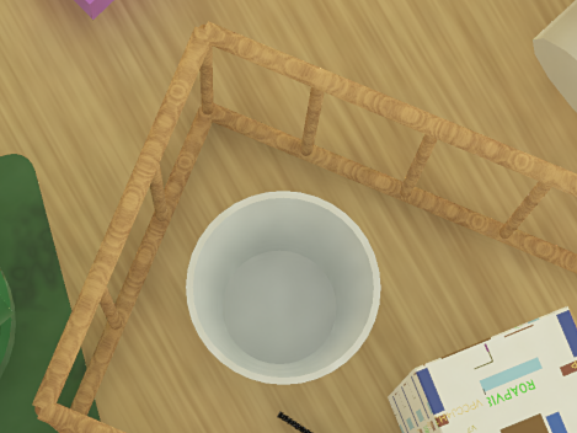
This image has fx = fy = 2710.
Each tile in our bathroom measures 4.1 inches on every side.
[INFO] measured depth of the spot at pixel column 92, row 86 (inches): 51.1
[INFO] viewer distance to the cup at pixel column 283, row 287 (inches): 50.5
